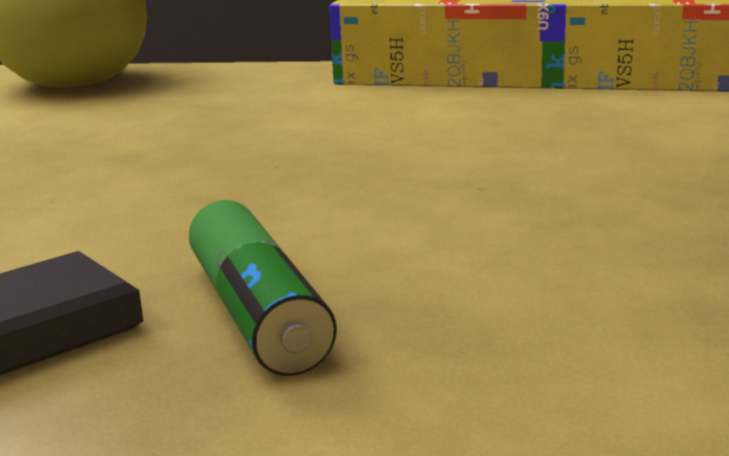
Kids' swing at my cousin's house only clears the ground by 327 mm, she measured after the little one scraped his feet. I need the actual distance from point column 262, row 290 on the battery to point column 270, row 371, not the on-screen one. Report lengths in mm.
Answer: 17 mm
